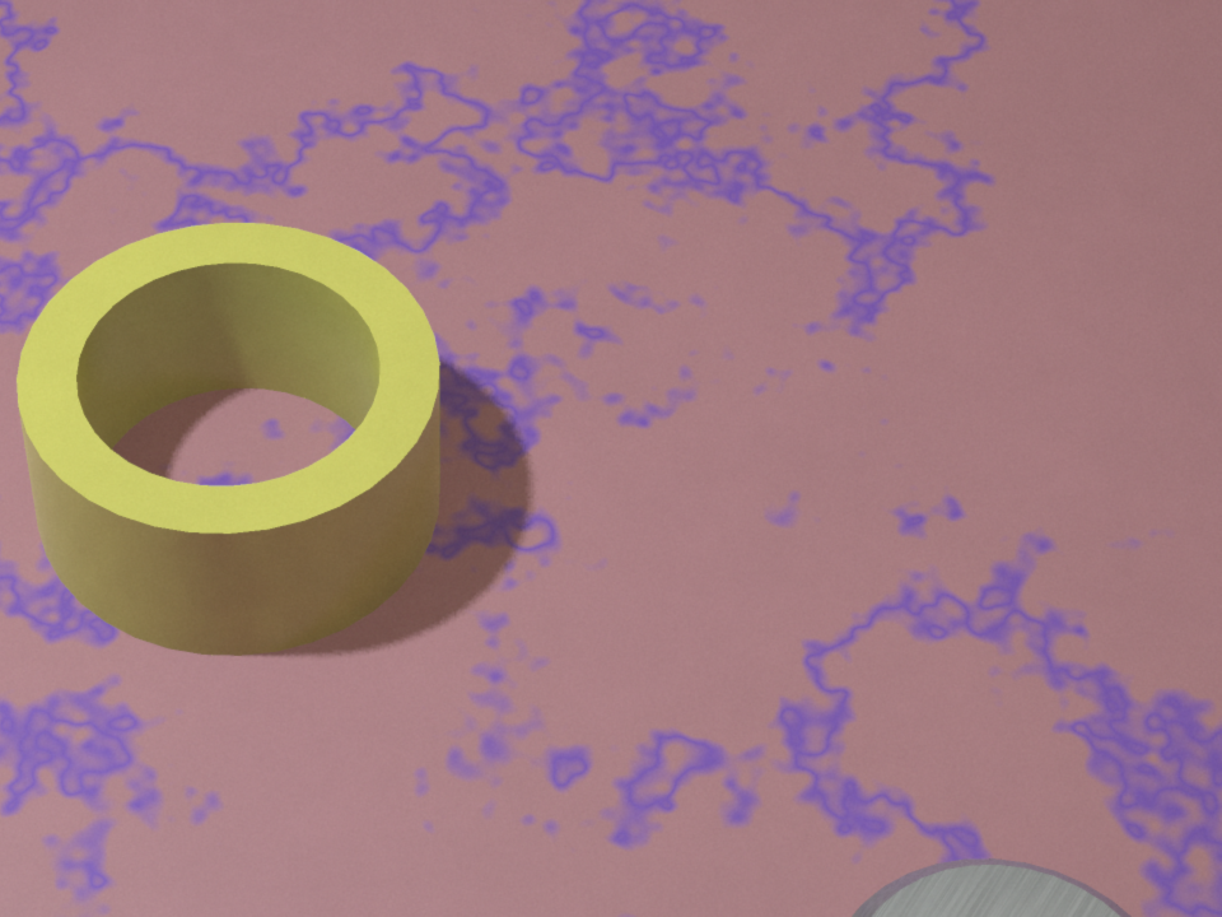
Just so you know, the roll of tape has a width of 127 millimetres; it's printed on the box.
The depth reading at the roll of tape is 976 millimetres.
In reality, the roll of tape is 127 millimetres wide.
